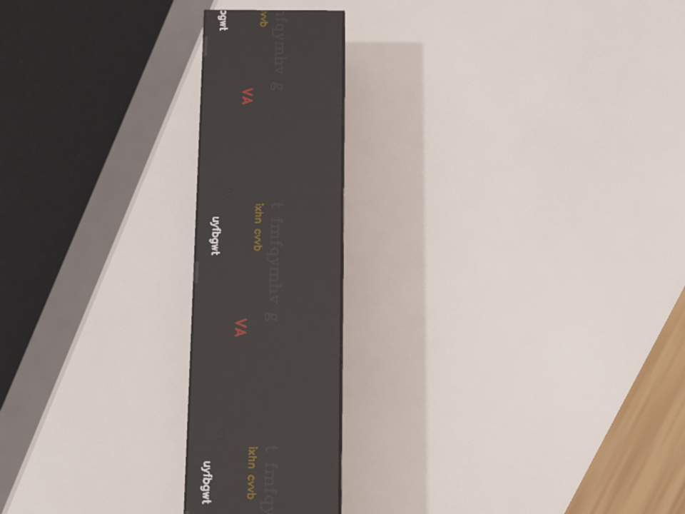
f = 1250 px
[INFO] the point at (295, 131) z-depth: 36.2 centimetres
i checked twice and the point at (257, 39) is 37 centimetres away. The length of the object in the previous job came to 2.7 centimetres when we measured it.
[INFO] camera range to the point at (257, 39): 37 centimetres
